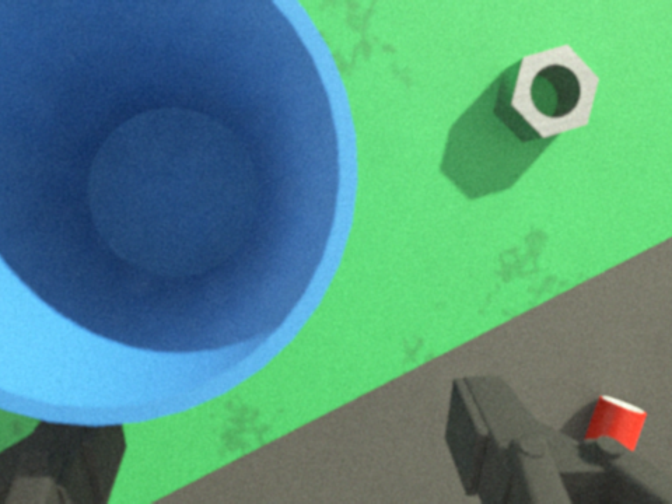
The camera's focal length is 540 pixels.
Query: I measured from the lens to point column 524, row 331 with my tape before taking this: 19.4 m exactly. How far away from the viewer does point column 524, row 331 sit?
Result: 19.4 m can't be right. It looks like about 19.4 centimeters.
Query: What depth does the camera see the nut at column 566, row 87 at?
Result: Around 18.4 centimeters
